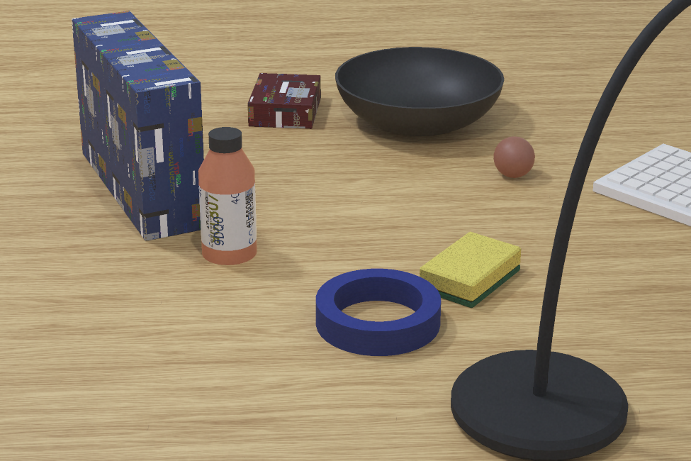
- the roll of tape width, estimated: 0.3 feet
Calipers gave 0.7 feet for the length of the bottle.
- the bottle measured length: 0.7 feet
